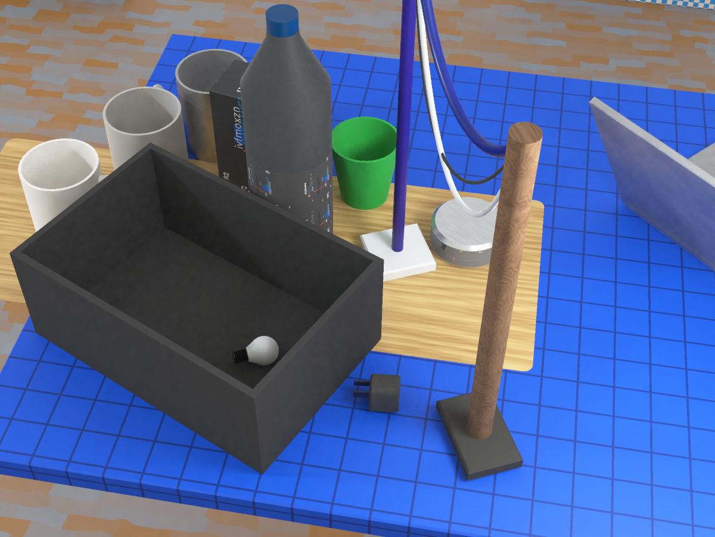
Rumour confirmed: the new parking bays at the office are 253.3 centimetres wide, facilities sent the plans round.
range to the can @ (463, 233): 117.4 centimetres
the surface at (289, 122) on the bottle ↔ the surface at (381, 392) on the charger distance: 27.1 centimetres
